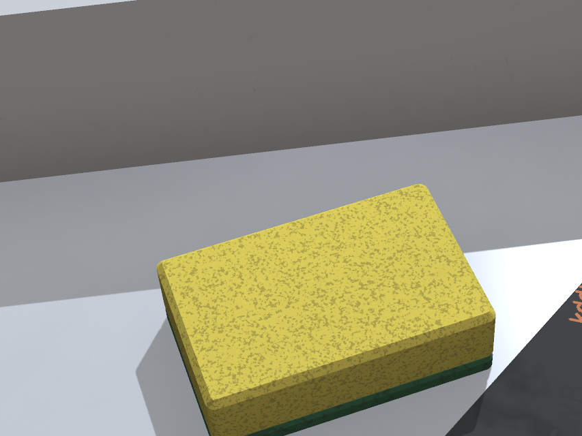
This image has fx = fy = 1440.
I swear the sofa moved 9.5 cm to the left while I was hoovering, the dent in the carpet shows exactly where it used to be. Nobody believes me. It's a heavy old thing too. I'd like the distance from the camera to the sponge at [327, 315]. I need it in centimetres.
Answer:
42.2 cm
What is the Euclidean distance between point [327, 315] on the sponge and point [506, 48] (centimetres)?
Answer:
11.8 cm
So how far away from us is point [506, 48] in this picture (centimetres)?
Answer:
47.8 cm
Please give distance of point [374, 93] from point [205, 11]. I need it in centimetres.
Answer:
6.9 cm
